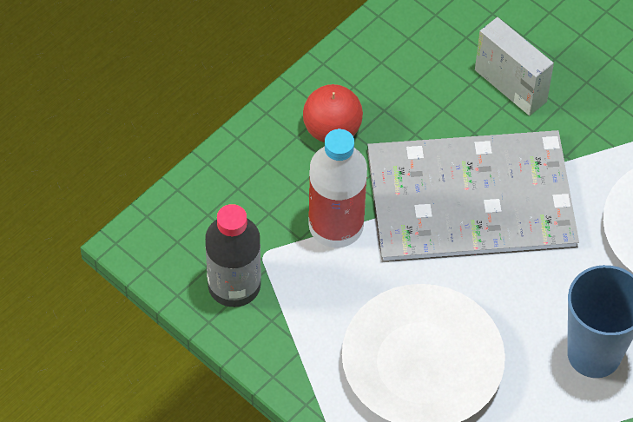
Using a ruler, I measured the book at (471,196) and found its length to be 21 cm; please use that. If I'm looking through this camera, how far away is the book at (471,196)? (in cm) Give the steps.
True size: about 21.0 cm (given)
Edge pixels: (375, 203), (569, 188)
Size in pixels = sqrt((569 - 375)^2 + (203 - 188)^2) = 195 px
Focal length: about 2170 px
Depth = focal length * true size / size in pixels = 2170 * 21.0 / 195 = 233.7 cm
